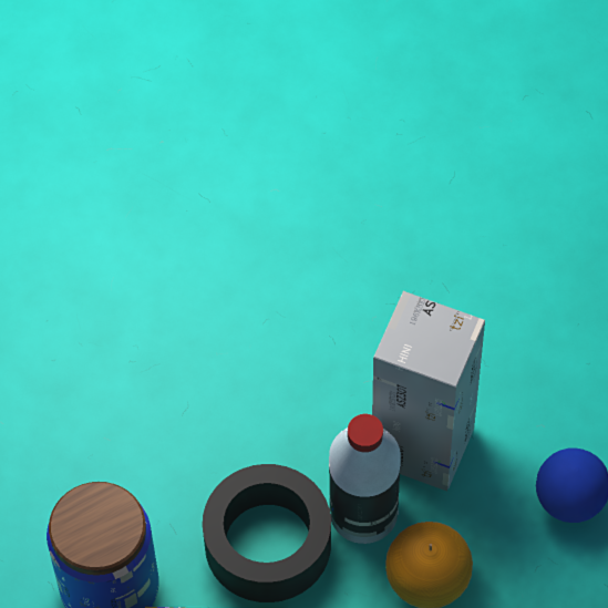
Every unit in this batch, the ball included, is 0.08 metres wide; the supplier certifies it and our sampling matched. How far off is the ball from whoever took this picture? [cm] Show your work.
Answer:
Physical span = 8.0 cm (given)
Opposite edges: (547, 459), (599, 511)
Span in the image = √((599 - 547)² + (511 - 459)²) = 74 px
Focal length ≈ 2710 px
Depth = focal length × physical span / span in the image = 2710 × 8.0 / 74 = 293.0 cm
